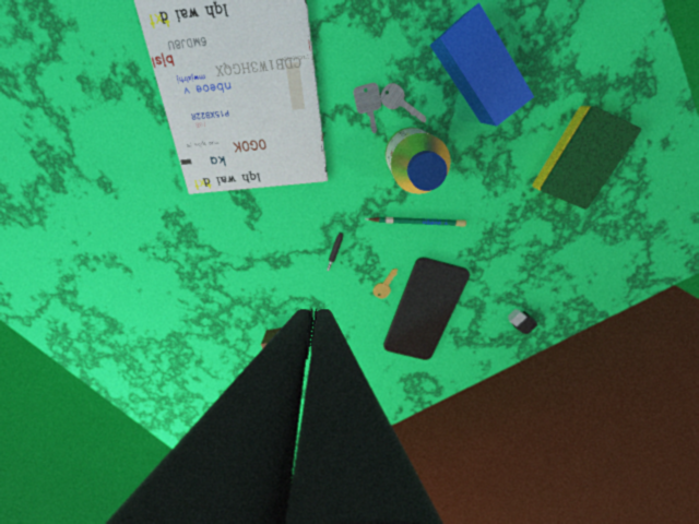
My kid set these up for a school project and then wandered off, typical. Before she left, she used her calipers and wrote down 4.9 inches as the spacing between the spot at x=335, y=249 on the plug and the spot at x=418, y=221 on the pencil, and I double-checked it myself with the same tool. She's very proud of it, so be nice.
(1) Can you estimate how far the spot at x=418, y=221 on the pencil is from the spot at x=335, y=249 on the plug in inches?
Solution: 4.9 inches.
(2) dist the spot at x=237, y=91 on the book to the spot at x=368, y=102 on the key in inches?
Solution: 6.3 inches.
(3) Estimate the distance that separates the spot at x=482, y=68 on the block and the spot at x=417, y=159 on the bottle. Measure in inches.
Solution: 5.4 inches.
